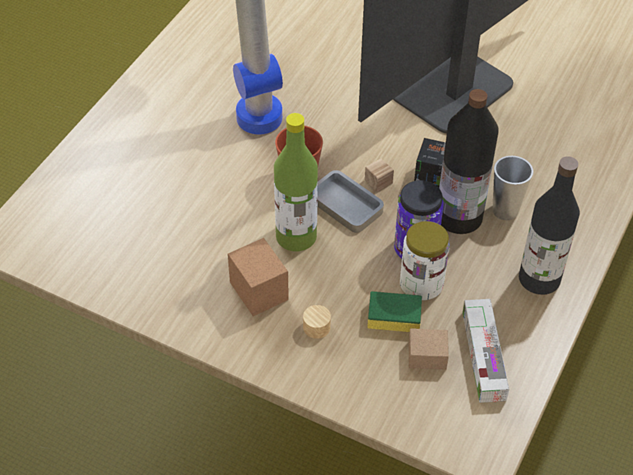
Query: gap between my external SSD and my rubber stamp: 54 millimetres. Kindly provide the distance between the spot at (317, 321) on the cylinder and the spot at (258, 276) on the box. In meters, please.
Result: Around 0.13 m.
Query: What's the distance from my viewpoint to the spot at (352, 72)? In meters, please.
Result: Around 2.44 m.
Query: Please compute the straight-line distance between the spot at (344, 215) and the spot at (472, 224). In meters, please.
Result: Around 0.24 m.
